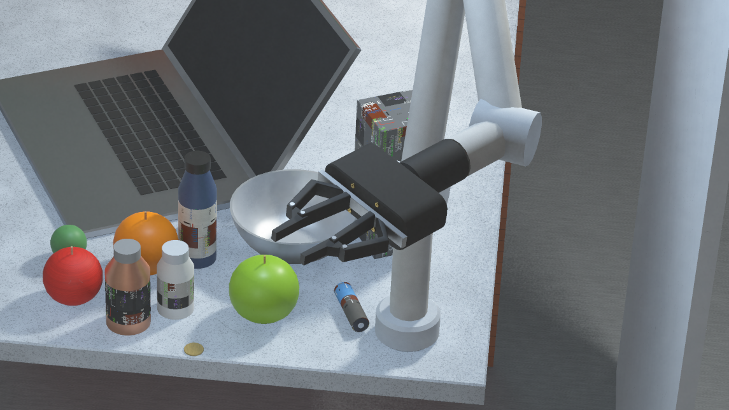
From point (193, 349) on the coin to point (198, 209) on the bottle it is 0.2 m.
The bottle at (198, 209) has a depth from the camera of 2.8 m.
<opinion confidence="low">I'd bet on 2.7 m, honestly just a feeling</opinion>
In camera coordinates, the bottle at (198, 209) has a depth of 2.8 m.
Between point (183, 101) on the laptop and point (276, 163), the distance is 0.2 m.
